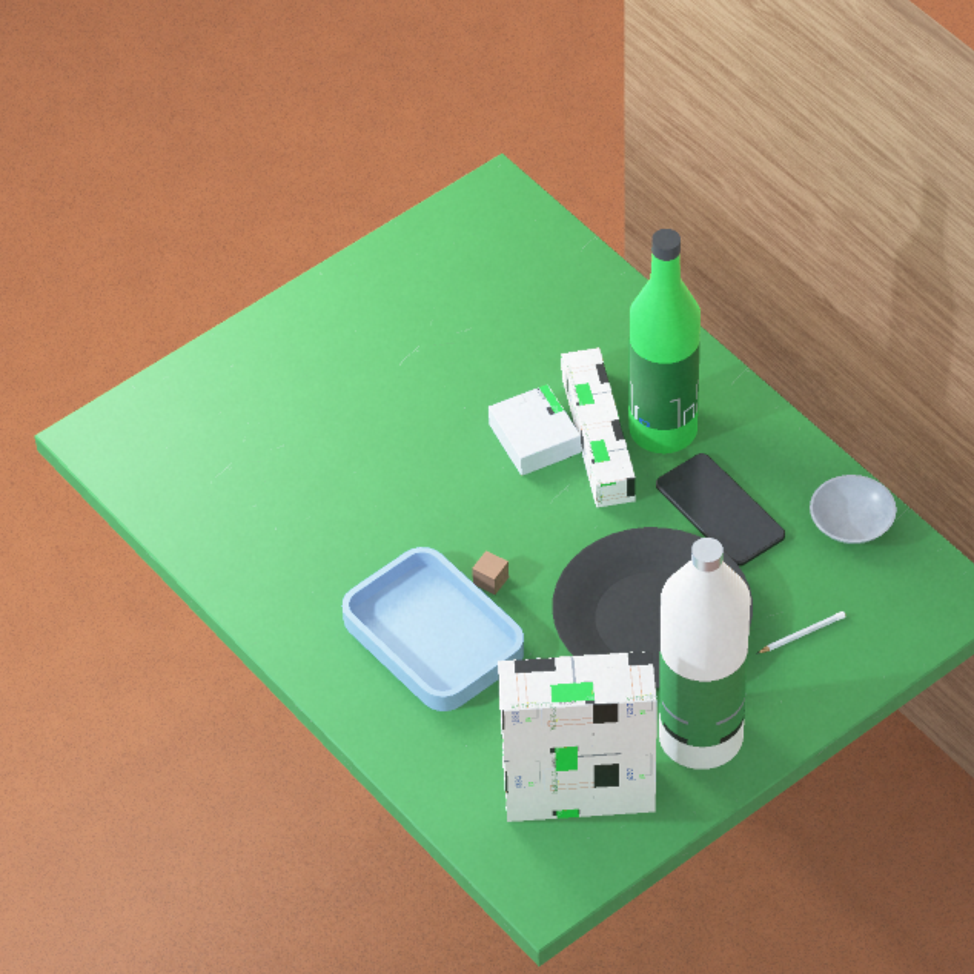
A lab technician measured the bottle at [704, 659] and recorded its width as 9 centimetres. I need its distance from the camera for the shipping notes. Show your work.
Actual span ≈ 9.0 cm, as given
Endpoints: (661, 652), (747, 654)
Span in pixels = √((747 − 661)² + (654 − 652)²) = 86 px
Focal length ≈ 3370 px
Depth = focal length × actual span / span in pixels = 3370 × 9.0 / 86 = 352.7 cm
